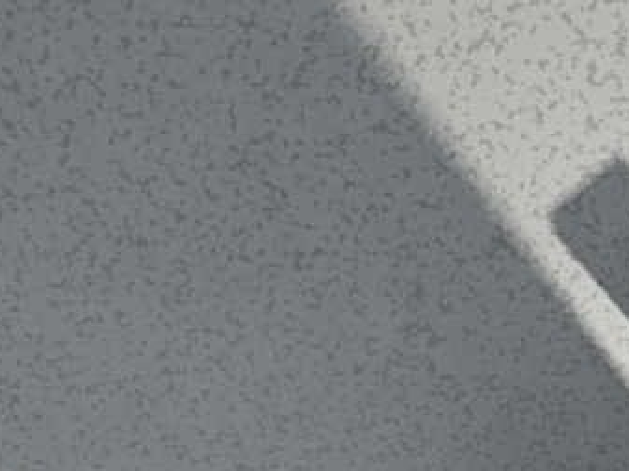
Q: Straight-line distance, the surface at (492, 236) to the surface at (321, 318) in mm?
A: approx. 30 millimeters
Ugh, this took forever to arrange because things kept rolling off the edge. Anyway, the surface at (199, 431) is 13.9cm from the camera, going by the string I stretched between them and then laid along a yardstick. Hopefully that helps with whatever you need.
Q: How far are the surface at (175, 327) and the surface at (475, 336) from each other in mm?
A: approx. 47 millimeters
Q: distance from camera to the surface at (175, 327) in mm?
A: approx. 131 millimeters
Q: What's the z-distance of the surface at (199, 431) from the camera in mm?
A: 139 millimeters
